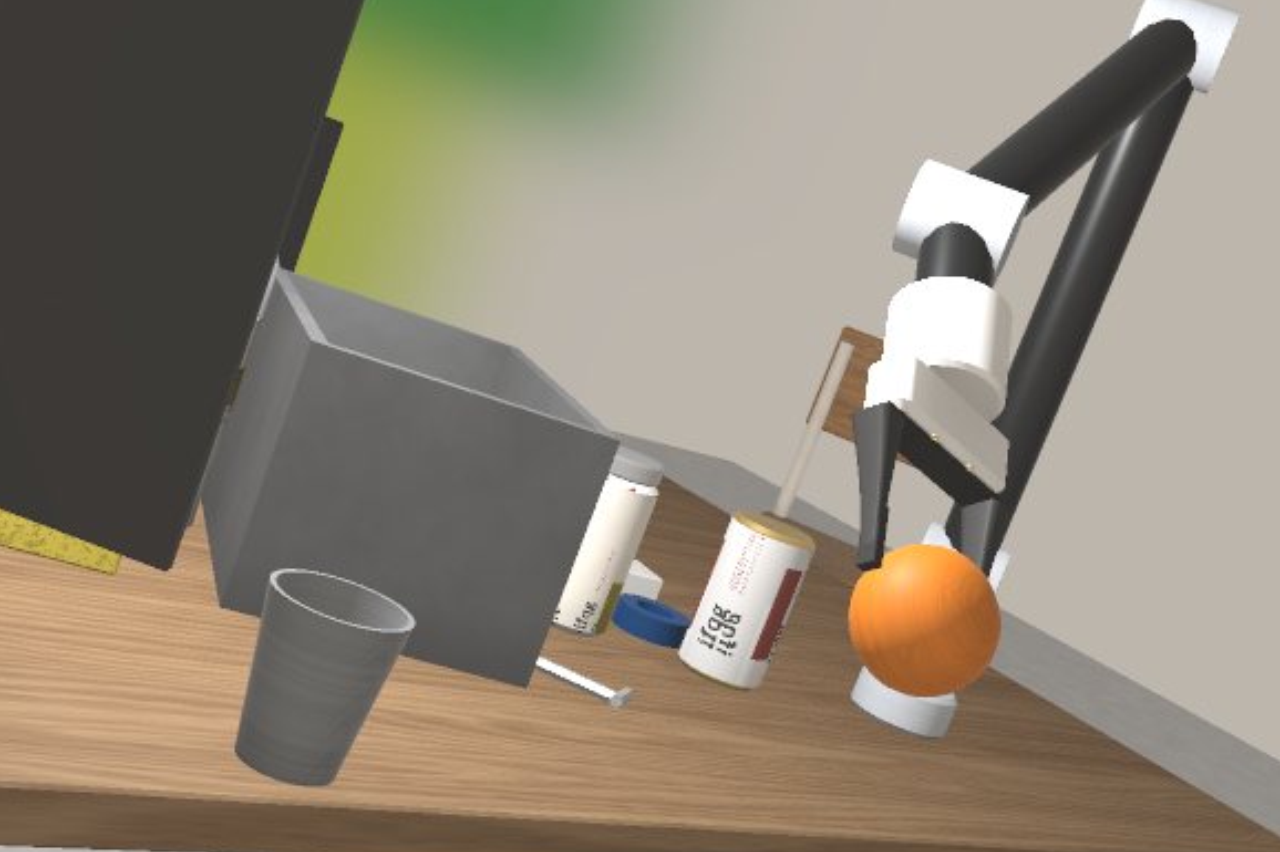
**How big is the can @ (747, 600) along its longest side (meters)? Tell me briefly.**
Probably 0.129 m.

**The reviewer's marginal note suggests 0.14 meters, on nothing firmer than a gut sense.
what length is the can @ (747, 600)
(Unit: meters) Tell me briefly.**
0.129 m or so.

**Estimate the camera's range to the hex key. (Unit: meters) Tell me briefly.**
1.146 m from the camera.

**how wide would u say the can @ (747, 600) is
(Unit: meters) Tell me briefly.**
Maybe 0.065 m.

